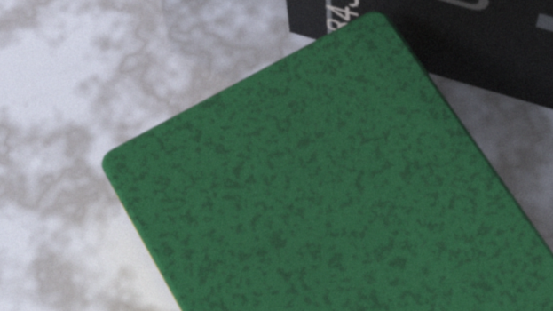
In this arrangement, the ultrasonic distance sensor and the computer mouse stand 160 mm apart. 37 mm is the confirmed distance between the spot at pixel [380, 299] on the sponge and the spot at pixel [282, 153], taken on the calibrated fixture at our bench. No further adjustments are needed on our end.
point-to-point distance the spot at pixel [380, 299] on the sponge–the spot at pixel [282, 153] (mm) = 37
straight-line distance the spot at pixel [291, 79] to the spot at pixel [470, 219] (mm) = 48
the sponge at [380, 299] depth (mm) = 224
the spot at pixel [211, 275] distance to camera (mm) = 228
